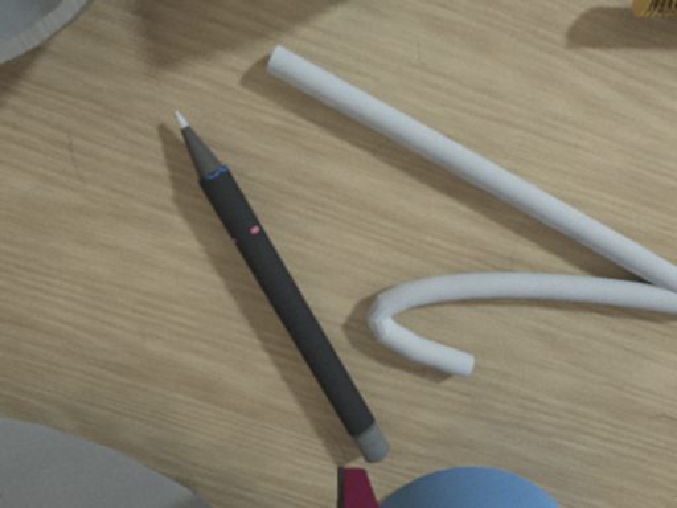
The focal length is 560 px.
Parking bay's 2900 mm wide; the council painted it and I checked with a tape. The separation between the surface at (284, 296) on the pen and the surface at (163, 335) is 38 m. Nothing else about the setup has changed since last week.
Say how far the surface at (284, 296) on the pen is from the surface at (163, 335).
About 38 mm, going by the photo. Is 38 m a typo?
